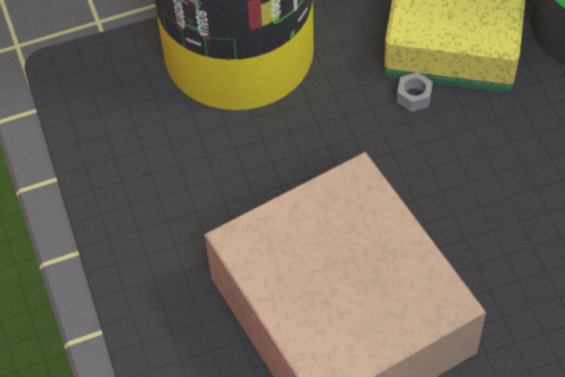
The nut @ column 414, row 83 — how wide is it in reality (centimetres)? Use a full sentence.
In reality, the nut @ column 414, row 83 is 1.6 cm wide.
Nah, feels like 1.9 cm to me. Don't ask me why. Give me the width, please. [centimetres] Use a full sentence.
The span of the nut @ column 414, row 83 from edge to edge is 1.6 cm.
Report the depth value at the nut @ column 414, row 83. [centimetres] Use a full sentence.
The camera is separated from the nut @ column 414, row 83 by 64.3 cm.
